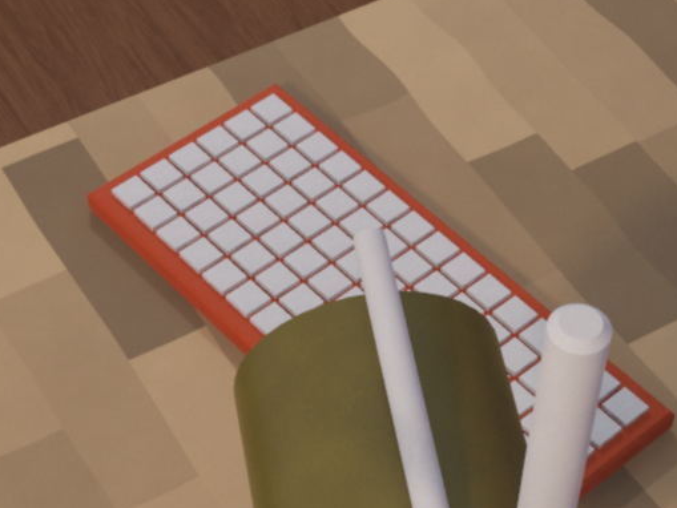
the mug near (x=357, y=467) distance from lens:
0.573 m
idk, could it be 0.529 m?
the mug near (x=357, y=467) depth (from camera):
0.573 m
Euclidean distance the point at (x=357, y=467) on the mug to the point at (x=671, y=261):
0.464 m
